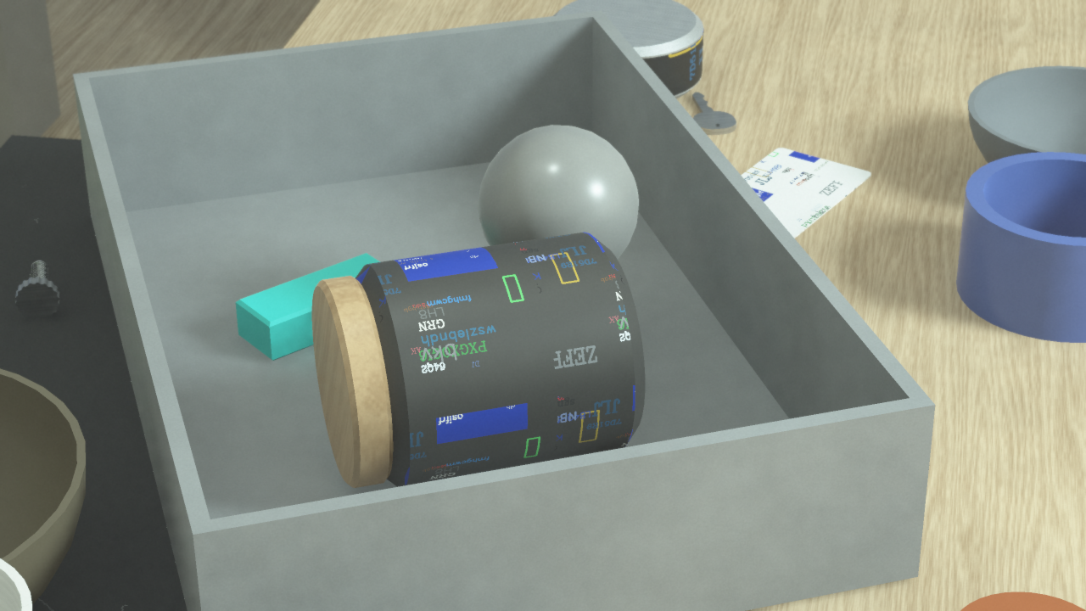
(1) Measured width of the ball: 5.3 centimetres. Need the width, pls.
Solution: Measured across, the ball comes to 5.3 centimetres.
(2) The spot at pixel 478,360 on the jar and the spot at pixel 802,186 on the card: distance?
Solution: The spot at pixel 478,360 on the jar and the spot at pixel 802,186 on the card are 27.1 centimetres apart.
